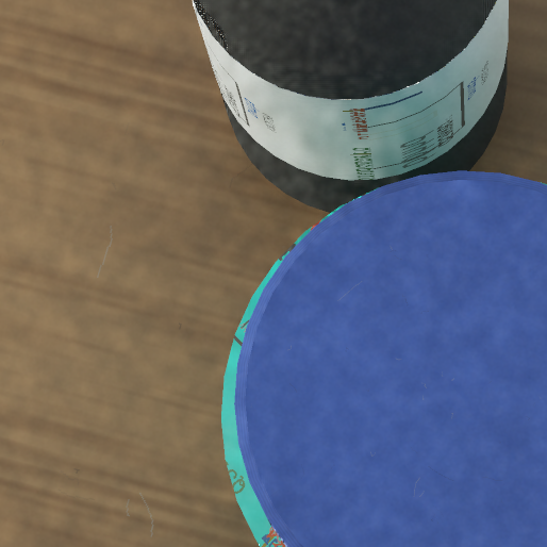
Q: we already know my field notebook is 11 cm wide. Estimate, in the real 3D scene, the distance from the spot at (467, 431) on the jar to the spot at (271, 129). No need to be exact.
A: approximately 11 cm
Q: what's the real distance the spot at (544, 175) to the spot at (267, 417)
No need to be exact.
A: approximately 17 cm
